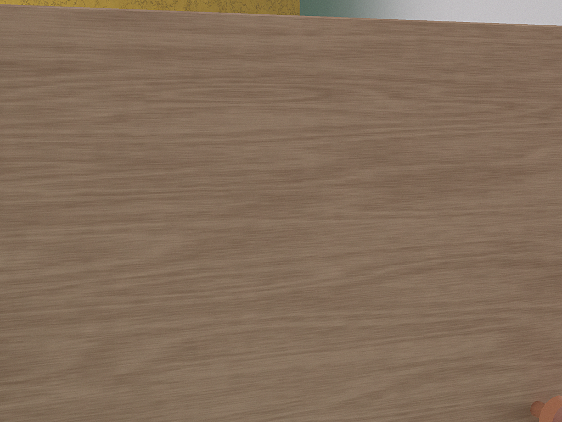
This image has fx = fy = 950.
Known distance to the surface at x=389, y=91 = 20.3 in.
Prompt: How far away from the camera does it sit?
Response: 20.3 in

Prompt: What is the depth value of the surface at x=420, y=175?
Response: 20.9 in

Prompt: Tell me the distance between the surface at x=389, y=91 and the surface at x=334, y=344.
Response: 5.6 in

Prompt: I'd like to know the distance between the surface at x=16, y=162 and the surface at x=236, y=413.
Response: 6.8 in

